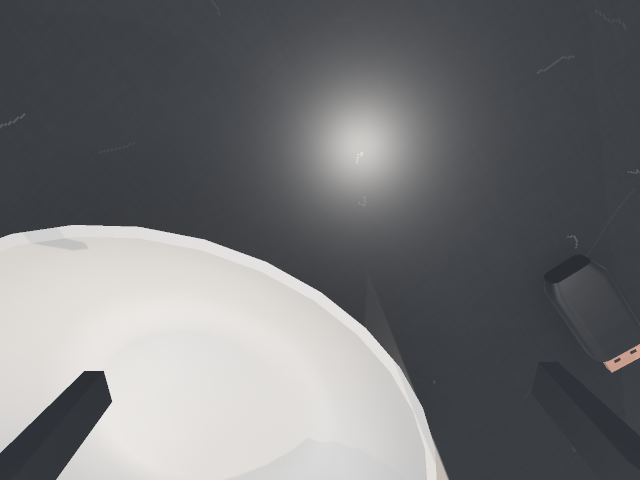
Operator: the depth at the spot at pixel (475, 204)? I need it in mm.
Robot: 119
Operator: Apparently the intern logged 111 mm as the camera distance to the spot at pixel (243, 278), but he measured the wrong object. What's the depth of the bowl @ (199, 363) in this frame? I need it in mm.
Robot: 137
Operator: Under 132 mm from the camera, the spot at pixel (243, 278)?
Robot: Yep.
